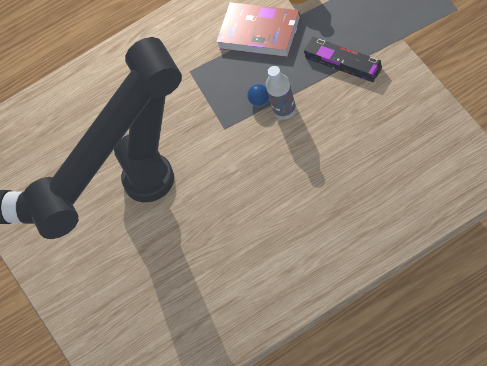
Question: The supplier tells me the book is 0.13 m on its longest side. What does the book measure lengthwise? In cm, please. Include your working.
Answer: Real size ≈ 13.0 cm (your figure)
No estimate is needed, so the answer is 13.0 cm.
